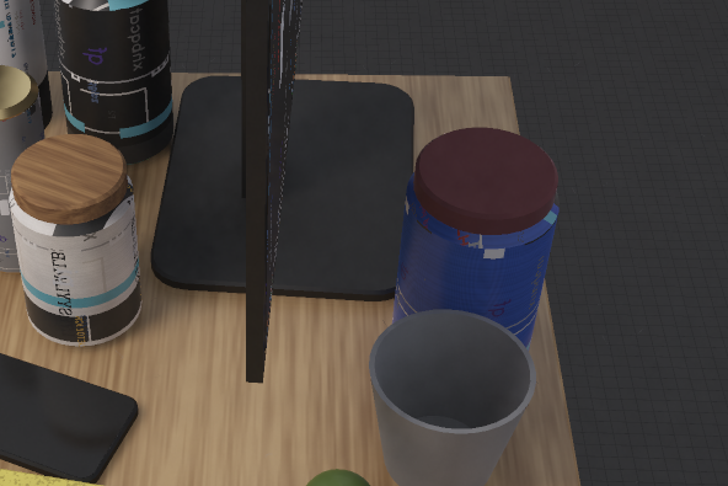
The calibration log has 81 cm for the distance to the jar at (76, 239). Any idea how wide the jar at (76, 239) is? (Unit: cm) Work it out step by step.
Depth: about 81.0 cm (from the question)
Opposite edges: (16, 244), (135, 235)
Span in pixels = sqrt((135 - 16)^2 + (244 - 235)^2) = 119 px
Focal length: about 1390 px
True span = depth * span in pixels / focal length = 81.0 * 119 / 1390 = 6.9 cm
